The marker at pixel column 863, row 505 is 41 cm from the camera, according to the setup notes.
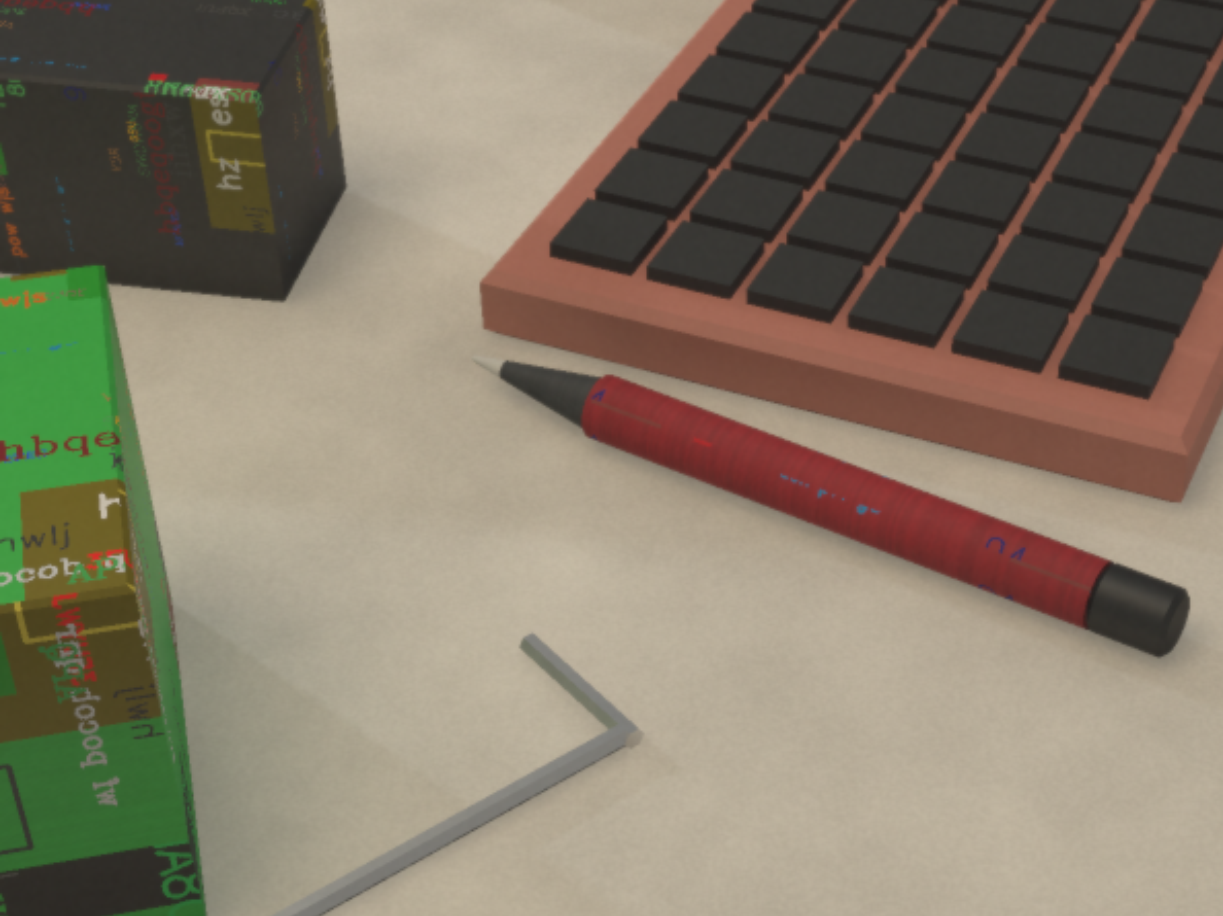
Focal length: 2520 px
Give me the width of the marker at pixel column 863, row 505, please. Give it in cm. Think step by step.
Depth ~ 41.0 cm (given)
Opposite edges: (817, 522), (841, 459)
Size in the image = sqrt((841 - 817)**2 + (522 - 459)**2) = 67 px
Actual size = depth * size in the image / focal length = 41.0 * 67 / 2520 = 1.1 cm
